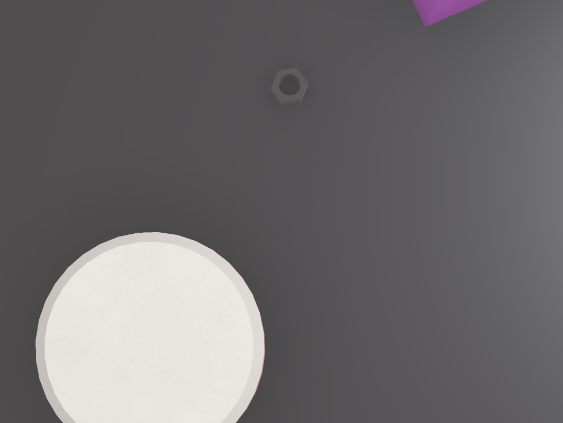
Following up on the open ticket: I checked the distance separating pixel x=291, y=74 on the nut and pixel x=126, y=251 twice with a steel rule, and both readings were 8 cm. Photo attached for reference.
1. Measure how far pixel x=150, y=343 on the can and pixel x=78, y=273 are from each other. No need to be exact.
I get 3 cm.
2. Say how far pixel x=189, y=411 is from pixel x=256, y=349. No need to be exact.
I get 3 cm.
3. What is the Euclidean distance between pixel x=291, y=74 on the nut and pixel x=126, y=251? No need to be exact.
8 cm, going by the figure you gave.
